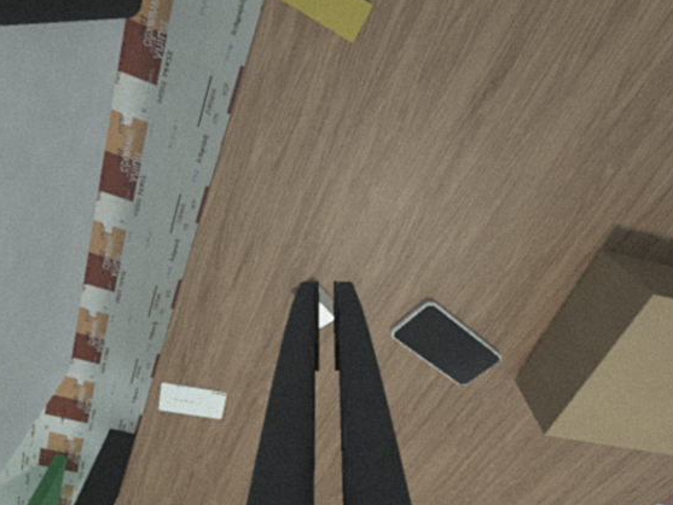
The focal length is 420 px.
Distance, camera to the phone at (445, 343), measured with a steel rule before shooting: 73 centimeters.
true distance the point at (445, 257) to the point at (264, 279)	28 centimeters.
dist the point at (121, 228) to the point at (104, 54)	69 centimeters.
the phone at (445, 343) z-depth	73 centimeters.
